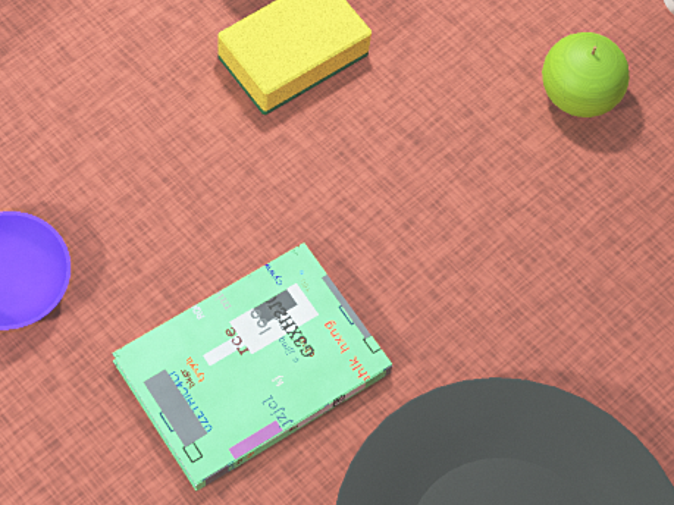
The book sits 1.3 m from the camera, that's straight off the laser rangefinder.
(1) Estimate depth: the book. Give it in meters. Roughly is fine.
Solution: 1.3 m
